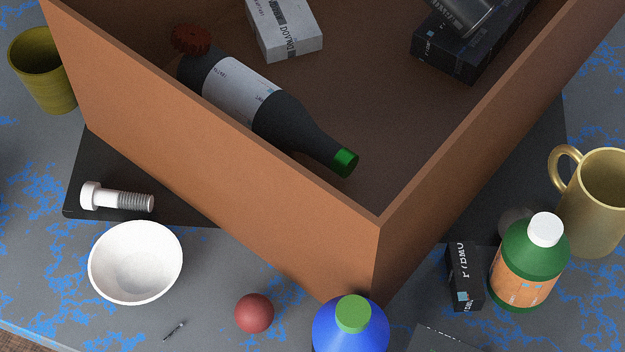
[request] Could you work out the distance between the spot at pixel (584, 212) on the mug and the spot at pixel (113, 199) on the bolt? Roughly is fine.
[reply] about 48 cm
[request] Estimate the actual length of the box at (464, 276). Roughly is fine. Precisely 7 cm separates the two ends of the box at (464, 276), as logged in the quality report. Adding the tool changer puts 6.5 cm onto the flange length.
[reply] 7 cm
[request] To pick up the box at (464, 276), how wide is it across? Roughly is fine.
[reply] about 3 cm
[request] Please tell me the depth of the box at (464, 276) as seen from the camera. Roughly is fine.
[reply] about 81 cm
